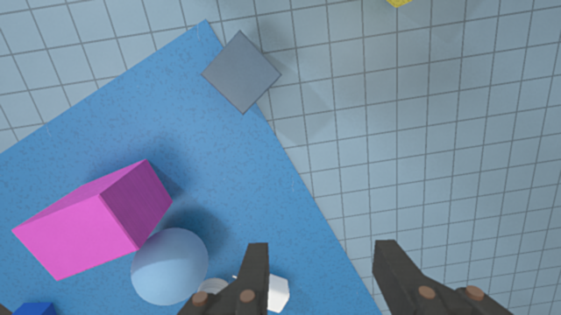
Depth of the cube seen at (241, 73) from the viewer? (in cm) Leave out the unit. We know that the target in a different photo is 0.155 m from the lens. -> 18.4
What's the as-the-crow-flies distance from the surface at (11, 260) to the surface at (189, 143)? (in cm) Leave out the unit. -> 23.5
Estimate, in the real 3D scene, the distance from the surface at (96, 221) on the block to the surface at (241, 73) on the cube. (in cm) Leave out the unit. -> 14.5
